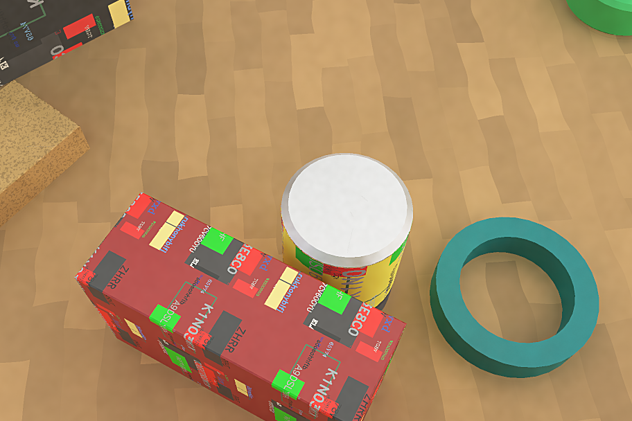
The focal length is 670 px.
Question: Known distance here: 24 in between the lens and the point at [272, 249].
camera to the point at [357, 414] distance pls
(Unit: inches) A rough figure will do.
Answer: roughly 16 in

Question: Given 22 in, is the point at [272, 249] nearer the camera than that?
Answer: no

